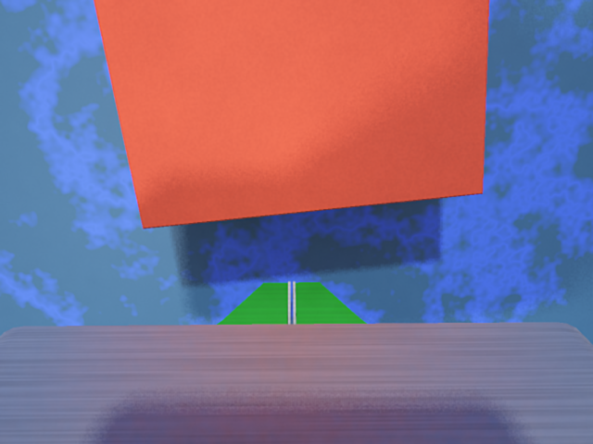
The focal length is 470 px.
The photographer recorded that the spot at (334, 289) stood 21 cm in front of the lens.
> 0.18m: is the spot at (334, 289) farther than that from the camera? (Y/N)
Y
